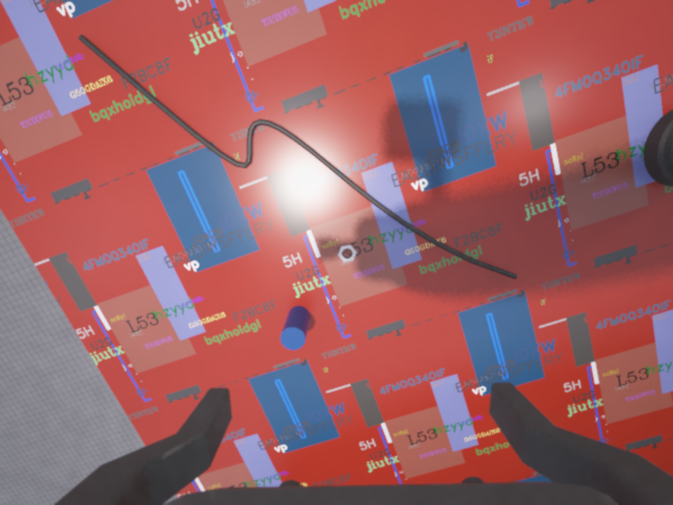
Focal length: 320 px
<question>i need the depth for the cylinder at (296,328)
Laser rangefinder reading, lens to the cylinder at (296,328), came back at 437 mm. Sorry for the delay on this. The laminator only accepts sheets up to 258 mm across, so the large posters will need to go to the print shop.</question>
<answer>437 mm</answer>
